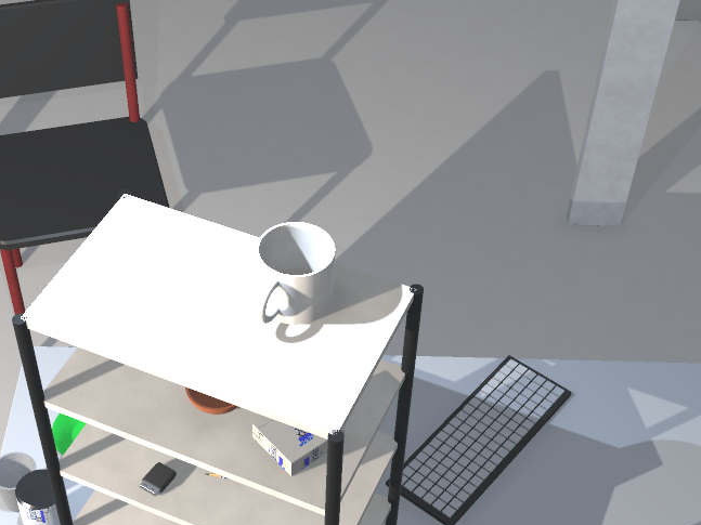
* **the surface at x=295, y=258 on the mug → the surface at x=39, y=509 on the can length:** 0.6 m
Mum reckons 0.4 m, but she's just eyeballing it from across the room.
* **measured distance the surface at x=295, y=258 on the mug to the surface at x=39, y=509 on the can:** 0.6 m
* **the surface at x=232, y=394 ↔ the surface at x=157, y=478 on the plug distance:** 0.3 m
